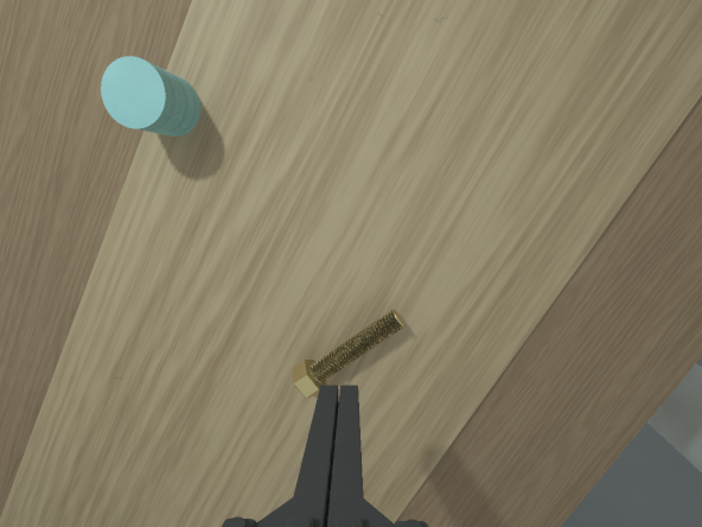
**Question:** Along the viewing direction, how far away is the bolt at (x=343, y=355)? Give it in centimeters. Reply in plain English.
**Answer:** Maybe 21.4cm.

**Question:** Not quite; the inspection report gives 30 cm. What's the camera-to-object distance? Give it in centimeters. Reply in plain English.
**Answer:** It's 30cm.

